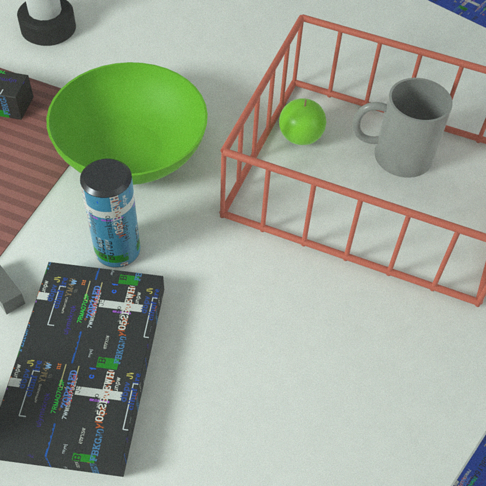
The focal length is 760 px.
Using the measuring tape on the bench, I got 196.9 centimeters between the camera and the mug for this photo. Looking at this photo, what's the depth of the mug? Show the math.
Distance = 196.9 cm, as given
There's nothing to calculate: the depth is 196.9 cm.
